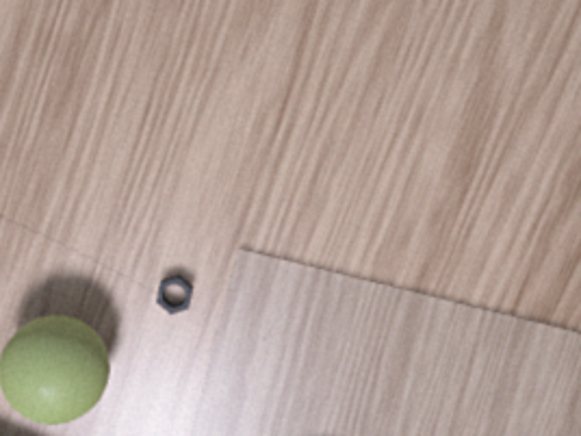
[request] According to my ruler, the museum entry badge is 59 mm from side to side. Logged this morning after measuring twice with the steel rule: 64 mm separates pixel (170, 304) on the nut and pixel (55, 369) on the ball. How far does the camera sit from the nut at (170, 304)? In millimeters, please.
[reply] approximately 433 mm
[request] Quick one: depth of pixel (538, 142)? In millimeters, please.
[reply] approximately 430 mm
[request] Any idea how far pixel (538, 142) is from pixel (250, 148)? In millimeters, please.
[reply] approximately 134 mm
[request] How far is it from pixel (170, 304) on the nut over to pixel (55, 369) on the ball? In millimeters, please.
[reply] 64 mm
